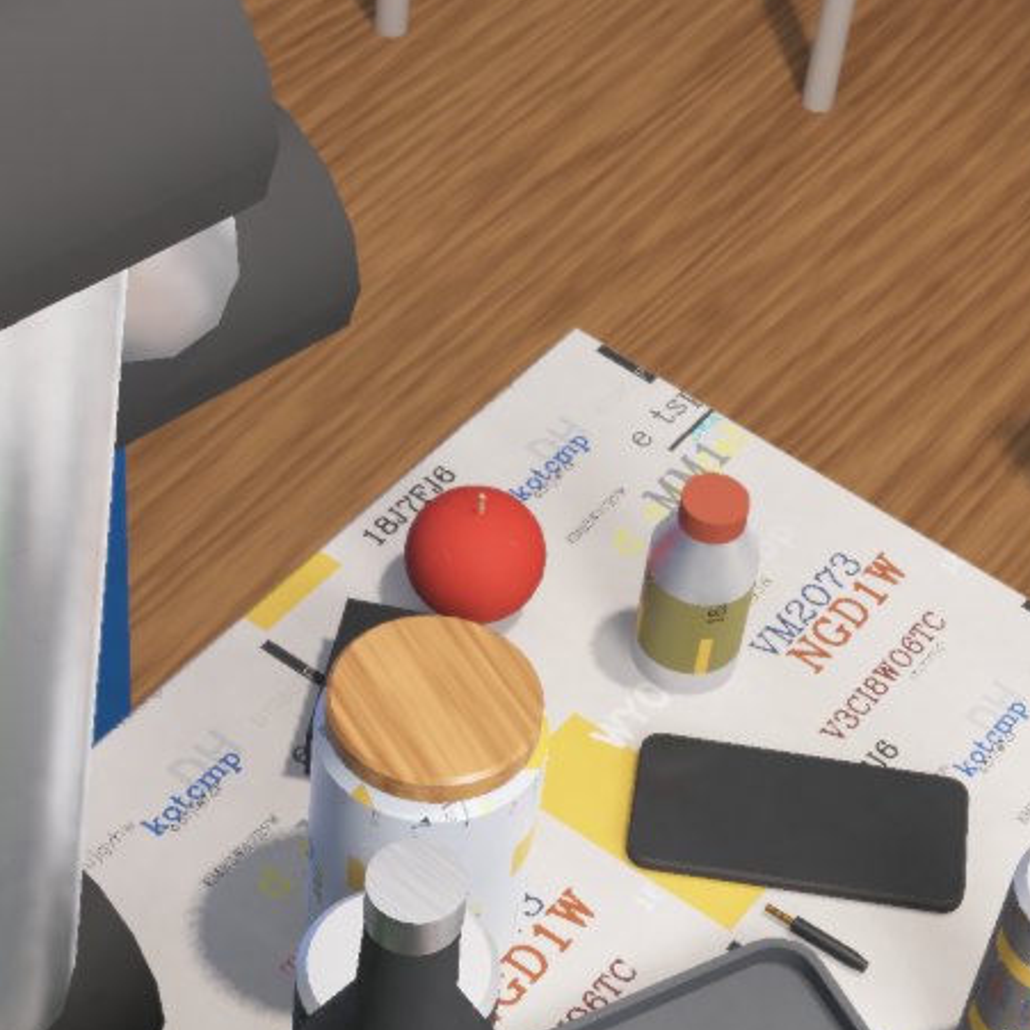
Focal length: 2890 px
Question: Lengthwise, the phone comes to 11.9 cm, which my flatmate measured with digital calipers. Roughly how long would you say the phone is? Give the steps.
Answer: Real size = 11.9 cm, as given
There's nothing to calculate: the length is 11.9 cm.
